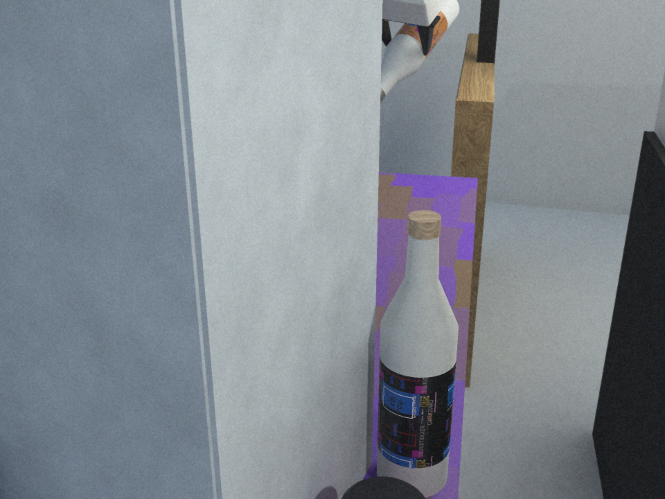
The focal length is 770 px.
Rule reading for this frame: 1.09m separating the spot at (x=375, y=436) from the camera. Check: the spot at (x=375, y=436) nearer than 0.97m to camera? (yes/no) No
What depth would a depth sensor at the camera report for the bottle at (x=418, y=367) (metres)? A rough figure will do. In camera coordinates, the bottle at (x=418, y=367) has a depth of 0.9m.
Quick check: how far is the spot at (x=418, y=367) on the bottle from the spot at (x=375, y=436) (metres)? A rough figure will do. The spot at (x=418, y=367) on the bottle and the spot at (x=375, y=436) are 0.23m apart.
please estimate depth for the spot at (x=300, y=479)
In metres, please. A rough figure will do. The distance between the lens and the spot at (x=300, y=479) is 0.8m.
